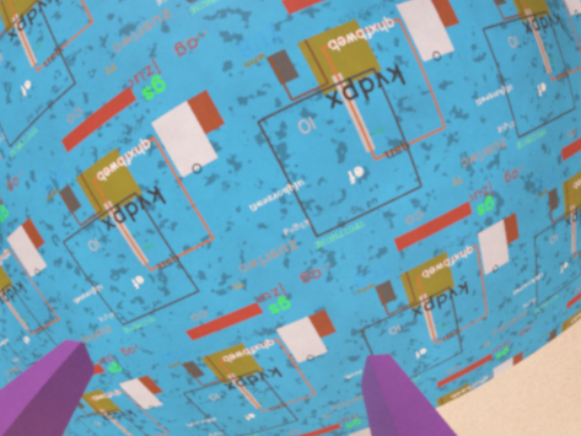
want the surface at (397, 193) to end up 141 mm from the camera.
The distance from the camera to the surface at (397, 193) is 194 mm.
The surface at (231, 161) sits 183 mm from the camera.
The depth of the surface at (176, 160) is 180 mm.
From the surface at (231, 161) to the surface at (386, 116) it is 94 mm.
